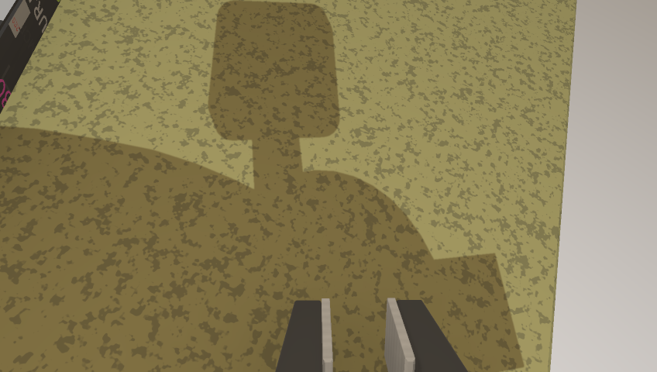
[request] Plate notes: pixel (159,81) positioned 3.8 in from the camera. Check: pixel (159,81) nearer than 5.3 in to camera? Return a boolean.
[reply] True
